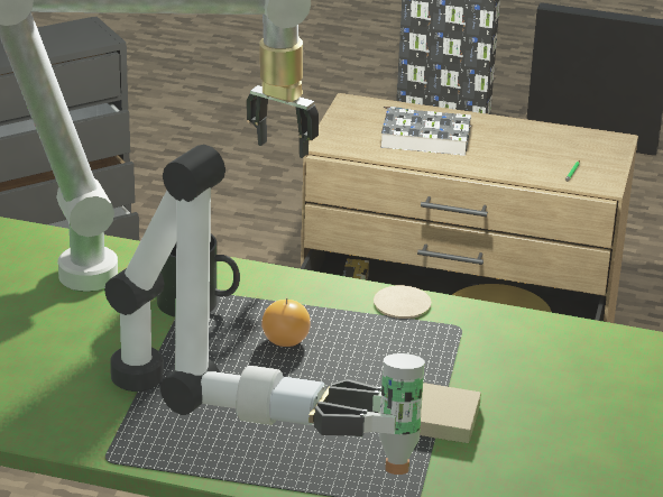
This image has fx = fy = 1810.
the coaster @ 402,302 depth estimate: 269 centimetres
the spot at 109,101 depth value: 396 centimetres
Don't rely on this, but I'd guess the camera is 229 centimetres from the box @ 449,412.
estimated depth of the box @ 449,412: 242 centimetres
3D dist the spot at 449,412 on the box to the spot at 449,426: 3 centimetres
